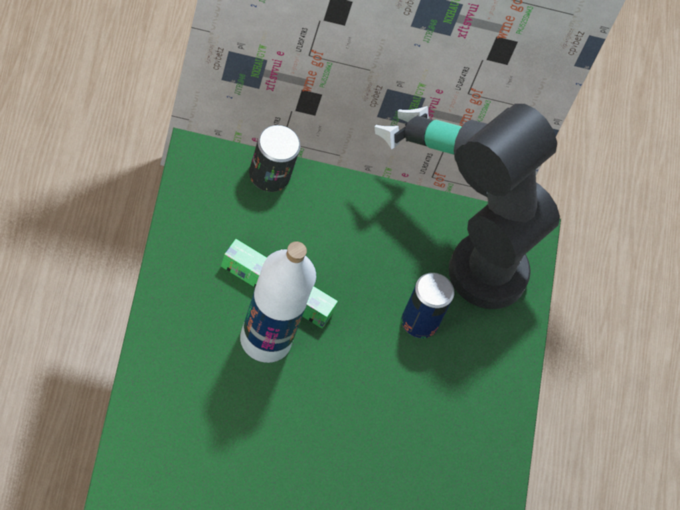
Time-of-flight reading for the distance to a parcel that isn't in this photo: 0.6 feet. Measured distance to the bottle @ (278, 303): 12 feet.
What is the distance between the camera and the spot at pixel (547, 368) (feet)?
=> 15.3 feet.
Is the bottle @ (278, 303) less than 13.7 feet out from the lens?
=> Yes.
